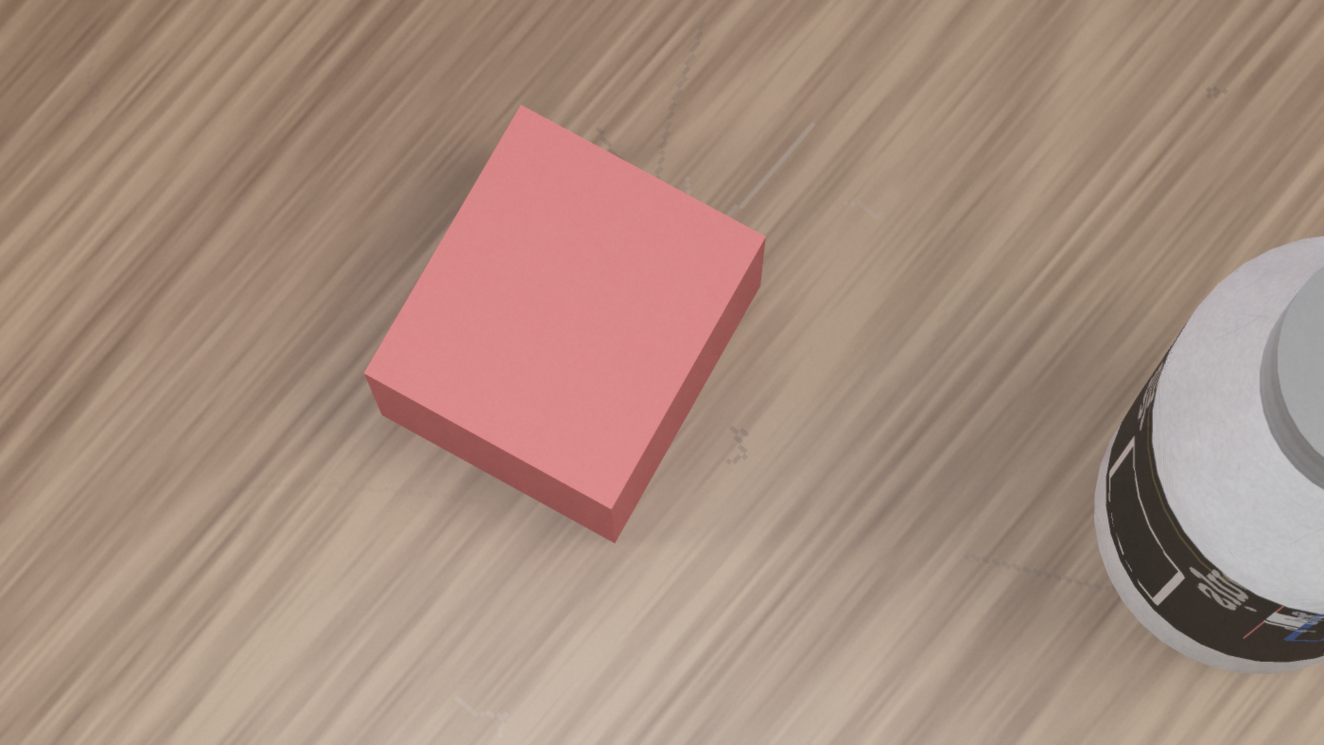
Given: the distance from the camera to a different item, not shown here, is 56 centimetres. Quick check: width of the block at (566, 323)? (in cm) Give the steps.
Depth ≈ 51.0 cm
Edges: (437, 249), (697, 395)
Apparent span = √((697 - 437)² + (395 - 249)²) = 298 px
Focal length ≈ 3560 px
True span = depth · apparent span / focal length = 51.0 · 298 / 3560 = 4.3 cm
